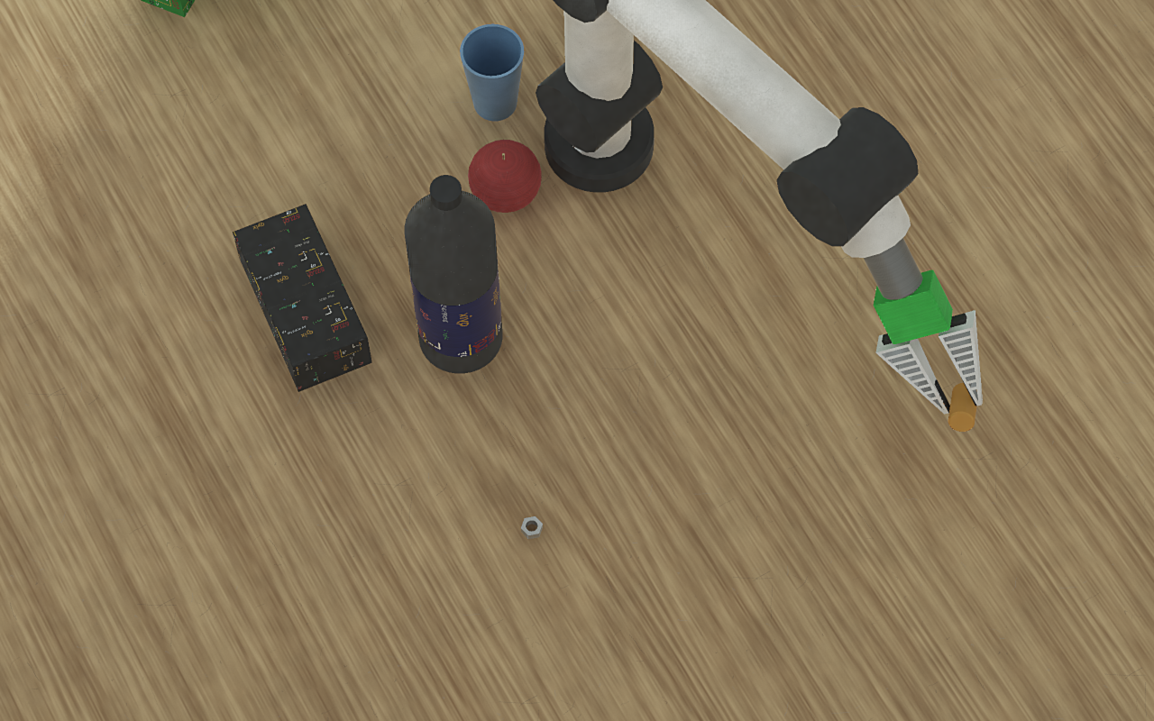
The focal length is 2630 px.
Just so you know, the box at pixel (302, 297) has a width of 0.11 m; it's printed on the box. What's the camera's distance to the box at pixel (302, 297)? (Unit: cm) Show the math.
True span = 11.0 cm (given)
Edges: (264, 314), (340, 280)
Span in pixels = √((340 − 264)² + (314 − 280)²) = 83 px
Depth = focal length × true span / span in pixels = 2630 × 11.0 / 83 = 348.6 cm
